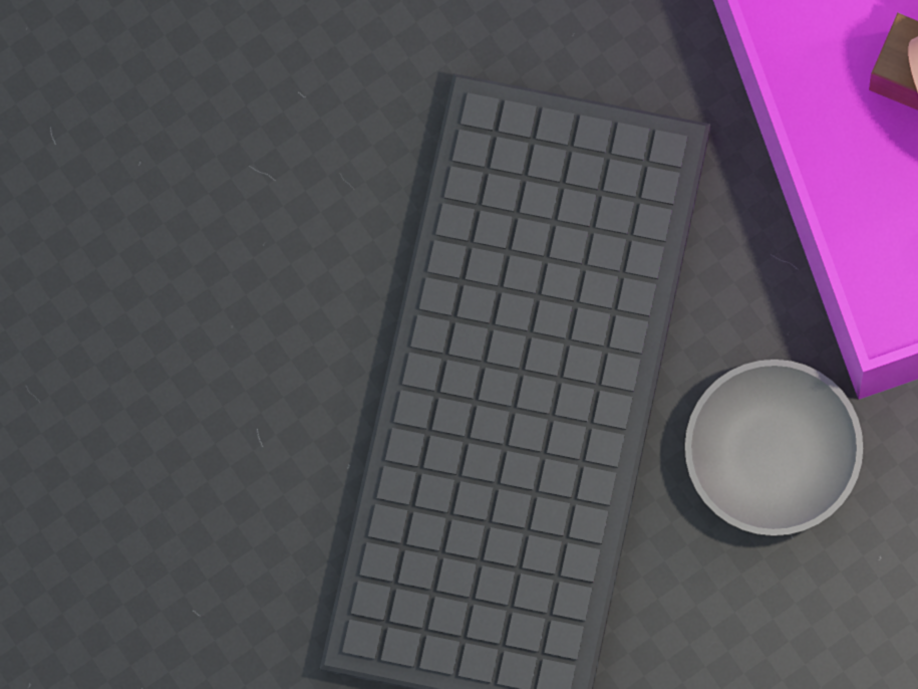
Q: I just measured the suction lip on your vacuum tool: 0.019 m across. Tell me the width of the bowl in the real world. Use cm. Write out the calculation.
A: Distance ~ 182.9 cm
Opposite edges: (685, 447), (862, 447)
Apparent size = 862 - 685 = 177 px
Focal length ~ 3790 px
True size = distance * apparent size / focal length = 182.9 * 177 / 3790 = 8.5 cm
